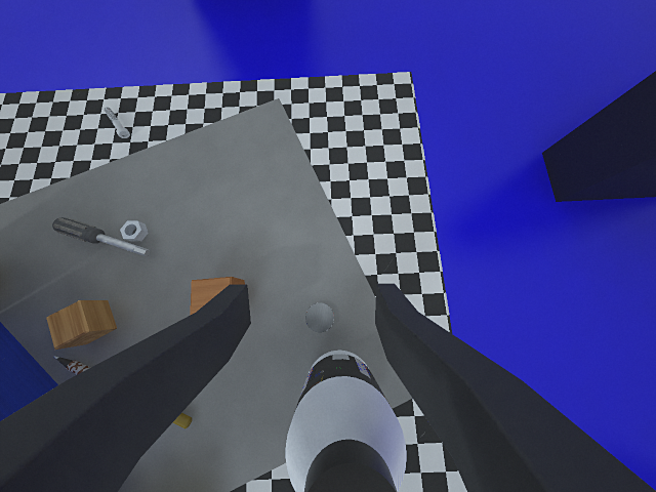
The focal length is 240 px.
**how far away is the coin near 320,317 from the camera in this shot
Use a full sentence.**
The camera sees the coin near 320,317 at a depth of 194 mm.

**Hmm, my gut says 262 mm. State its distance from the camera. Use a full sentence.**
The coin near 320,317 has a depth from the camera of 194 mm.

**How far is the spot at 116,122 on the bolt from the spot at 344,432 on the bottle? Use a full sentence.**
The vector from the spot at 116,122 on the bolt to the spot at 344,432 on the bottle has a length of 317 mm.

